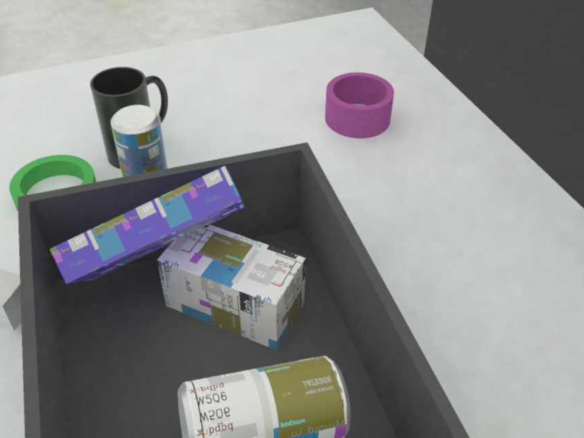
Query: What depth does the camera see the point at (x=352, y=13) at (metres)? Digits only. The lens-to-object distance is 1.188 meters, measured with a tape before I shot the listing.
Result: 1.188
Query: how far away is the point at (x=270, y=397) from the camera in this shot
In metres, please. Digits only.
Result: 0.484
